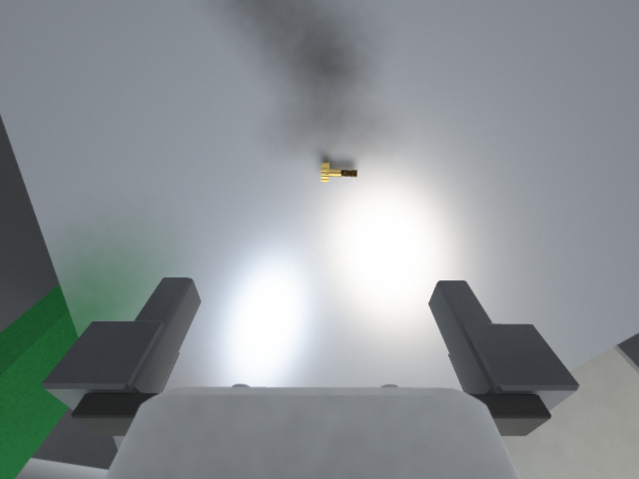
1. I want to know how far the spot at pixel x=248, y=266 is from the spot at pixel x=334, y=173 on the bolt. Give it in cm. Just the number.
13.6
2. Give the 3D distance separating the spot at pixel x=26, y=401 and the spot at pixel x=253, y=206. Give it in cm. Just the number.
126.6
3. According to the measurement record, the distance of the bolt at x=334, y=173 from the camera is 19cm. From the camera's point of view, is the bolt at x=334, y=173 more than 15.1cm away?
Yes
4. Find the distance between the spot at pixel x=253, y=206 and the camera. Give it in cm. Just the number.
22
